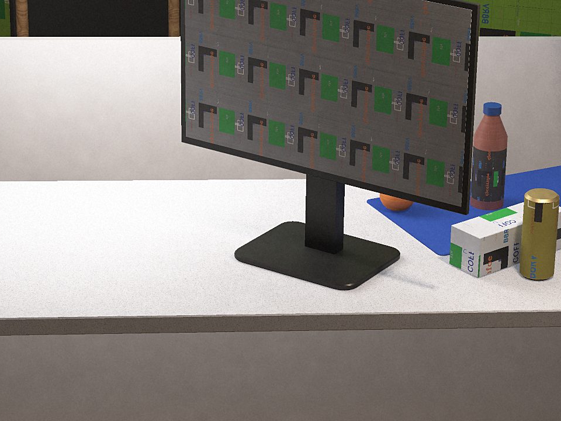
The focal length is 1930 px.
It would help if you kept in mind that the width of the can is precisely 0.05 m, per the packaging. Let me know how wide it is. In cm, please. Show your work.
Actual span = 5.0 cm (your figure)
Answer: 5.0 cm
